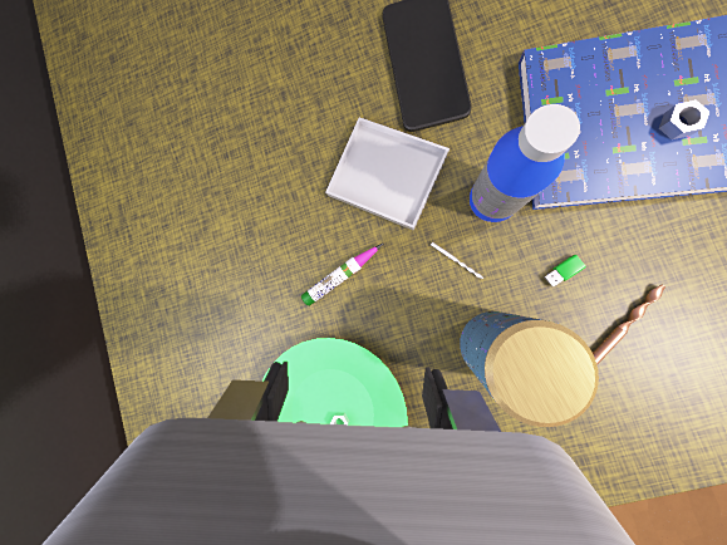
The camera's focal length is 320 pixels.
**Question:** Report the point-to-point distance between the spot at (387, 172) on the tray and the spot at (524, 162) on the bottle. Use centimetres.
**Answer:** From the spot at (387, 172) on the tray to the spot at (524, 162) on the bottle it is 15.9cm.

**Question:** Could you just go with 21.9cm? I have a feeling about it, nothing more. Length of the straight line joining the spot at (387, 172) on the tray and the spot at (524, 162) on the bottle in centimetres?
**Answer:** A string stretched from the spot at (387, 172) on the tray to the spot at (524, 162) on the bottle would measure 15.9cm.

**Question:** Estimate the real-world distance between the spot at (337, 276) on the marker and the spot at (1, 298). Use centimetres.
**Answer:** In the real scene, the spot at (337, 276) on the marker and the spot at (1, 298) are separated by 40.2cm, point to point.

